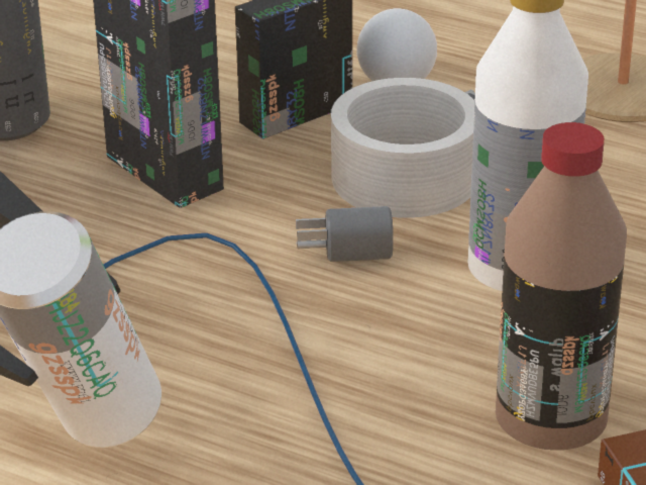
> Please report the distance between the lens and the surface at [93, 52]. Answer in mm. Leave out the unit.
1330
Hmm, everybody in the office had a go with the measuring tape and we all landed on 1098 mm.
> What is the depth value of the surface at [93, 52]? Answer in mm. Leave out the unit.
1098
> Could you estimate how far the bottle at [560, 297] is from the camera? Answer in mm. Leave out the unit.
743
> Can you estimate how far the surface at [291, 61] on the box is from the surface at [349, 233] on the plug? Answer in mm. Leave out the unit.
143
